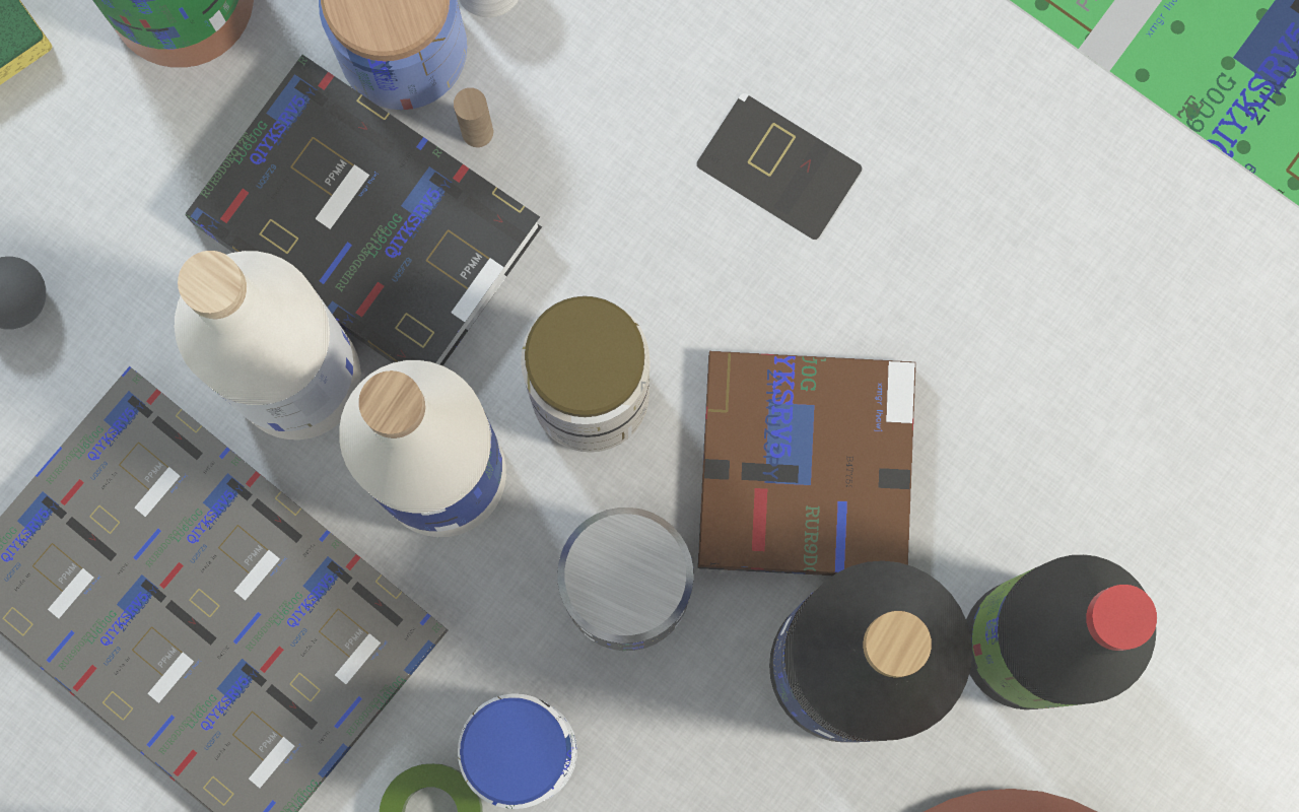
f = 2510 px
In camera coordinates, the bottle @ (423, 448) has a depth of 1.24 m.
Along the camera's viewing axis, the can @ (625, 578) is 1.36 m out.
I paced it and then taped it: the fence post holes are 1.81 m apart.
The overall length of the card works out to 0.09 m.
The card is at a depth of 1.5 m.
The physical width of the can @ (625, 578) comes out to 0.07 m.
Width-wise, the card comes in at 0.05 m.
